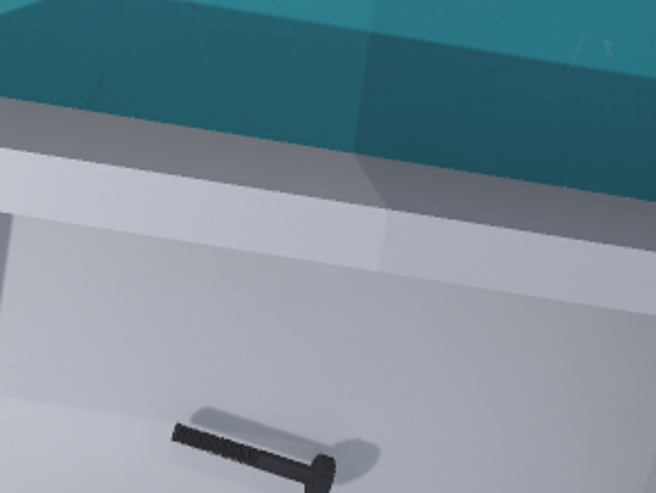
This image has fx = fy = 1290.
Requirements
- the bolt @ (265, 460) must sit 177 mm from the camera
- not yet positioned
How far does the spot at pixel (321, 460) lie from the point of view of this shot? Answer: roughly 193 mm
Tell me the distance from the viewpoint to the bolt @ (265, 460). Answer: roughly 191 mm
